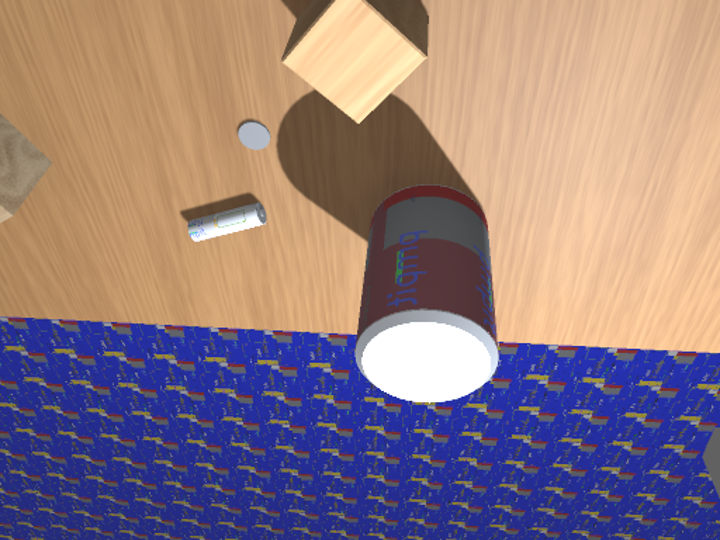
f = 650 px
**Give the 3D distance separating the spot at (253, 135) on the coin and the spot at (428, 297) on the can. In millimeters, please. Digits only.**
143

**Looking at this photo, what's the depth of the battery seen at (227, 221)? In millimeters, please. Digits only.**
409

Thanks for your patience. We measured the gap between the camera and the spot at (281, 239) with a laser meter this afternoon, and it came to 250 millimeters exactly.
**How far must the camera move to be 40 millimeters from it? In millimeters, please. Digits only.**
210

